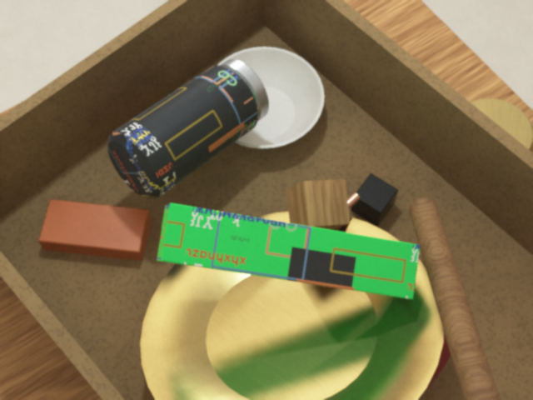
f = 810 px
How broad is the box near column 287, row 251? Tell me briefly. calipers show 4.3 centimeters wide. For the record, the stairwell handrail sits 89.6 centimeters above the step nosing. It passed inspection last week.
The box near column 287, row 251 has a width of 4.3 centimeters.
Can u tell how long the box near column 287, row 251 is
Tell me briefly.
The longest visible dimension of the box near column 287, row 251 is 20.6 centimeters.
